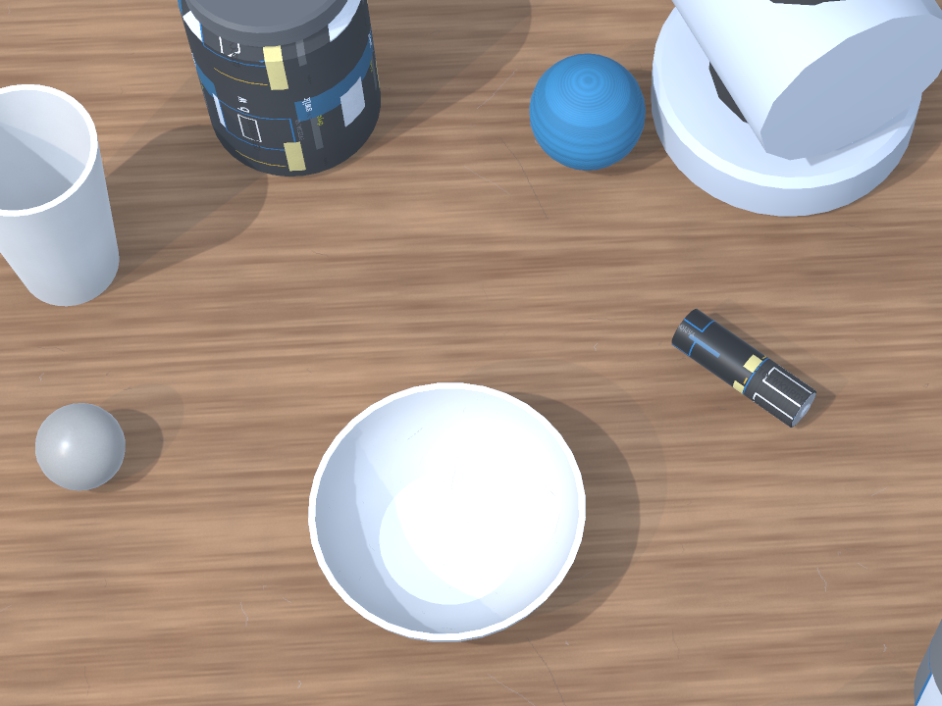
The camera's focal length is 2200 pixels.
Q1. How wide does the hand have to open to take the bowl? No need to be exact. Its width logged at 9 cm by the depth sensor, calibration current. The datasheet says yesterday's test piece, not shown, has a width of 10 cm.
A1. 9 cm

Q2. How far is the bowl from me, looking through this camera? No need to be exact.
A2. Depth: 74 cm.

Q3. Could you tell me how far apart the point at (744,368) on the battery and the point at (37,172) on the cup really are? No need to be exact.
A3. 25 cm

